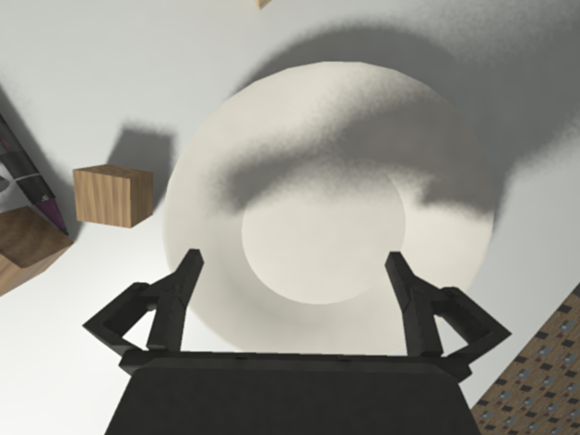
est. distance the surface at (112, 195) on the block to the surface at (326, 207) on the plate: 0.12 m.
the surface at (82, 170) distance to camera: 0.13 m.
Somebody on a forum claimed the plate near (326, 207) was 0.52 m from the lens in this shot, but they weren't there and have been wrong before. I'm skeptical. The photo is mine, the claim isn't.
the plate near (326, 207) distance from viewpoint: 0.16 m.
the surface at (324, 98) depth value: 0.12 m.
